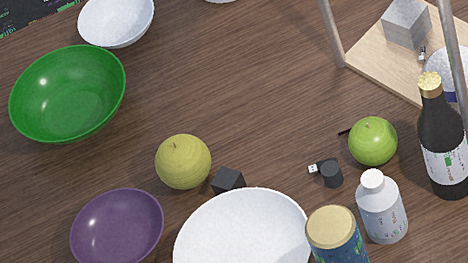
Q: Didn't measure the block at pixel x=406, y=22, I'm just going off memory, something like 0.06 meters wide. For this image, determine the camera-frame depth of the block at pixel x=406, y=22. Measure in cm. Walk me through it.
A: Real span ≈ 7.2 cm
Opposite edges: (384, 13), (428, 30)
Span in pixels = √((428 - 384)² + (30 - 13)²) = 47 px
Focal length ≈ 1350 px
Distance from the camera = focal length × real span / span in pixels = 1350 × 7.2 / 47 = 206.8 cm
